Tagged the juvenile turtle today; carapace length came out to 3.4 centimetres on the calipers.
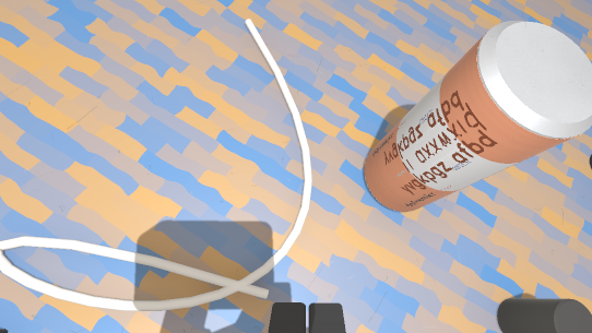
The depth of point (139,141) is 23 centimetres.
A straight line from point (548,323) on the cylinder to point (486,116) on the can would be 14 centimetres long.
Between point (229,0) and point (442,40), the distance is 18 centimetres.
